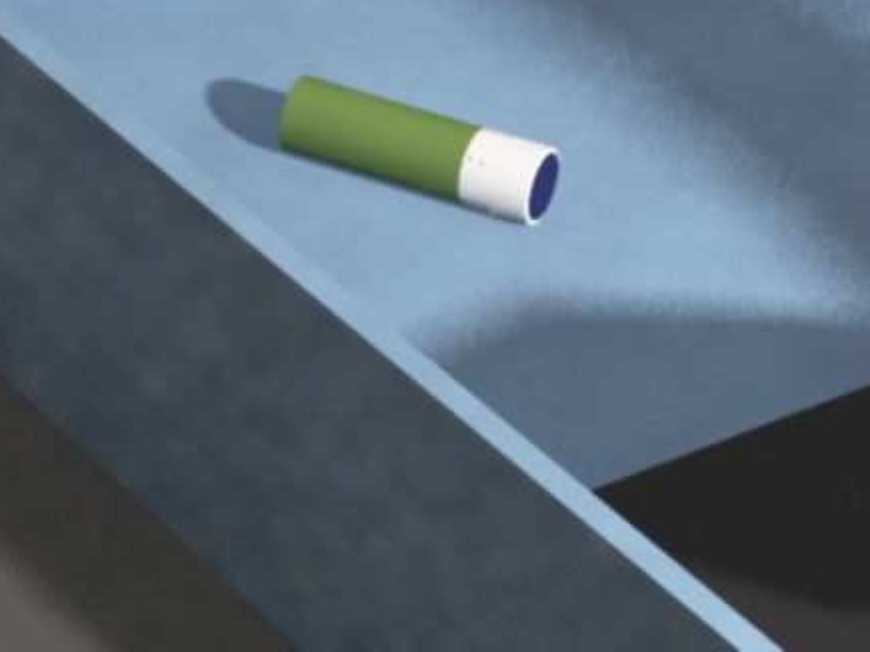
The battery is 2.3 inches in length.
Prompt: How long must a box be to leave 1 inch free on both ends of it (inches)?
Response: That comes to 4.3 inches.

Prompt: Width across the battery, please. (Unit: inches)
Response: 0.6 inches wide.

